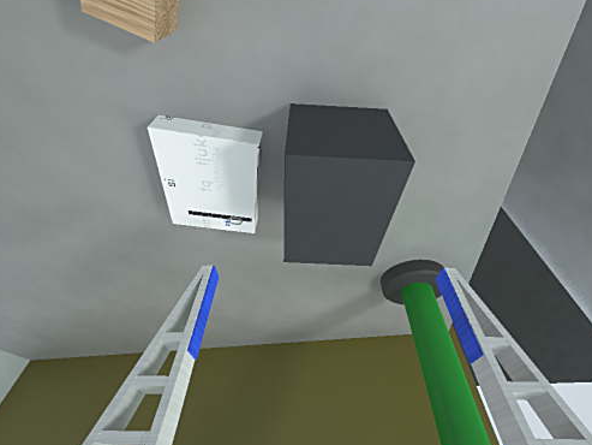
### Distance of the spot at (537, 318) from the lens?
2.051 m.

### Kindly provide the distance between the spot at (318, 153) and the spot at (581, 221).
0.591 m.

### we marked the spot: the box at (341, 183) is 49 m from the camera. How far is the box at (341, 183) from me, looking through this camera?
I think there's been a mix-up: it looks like 0.165 m, not 49 m.

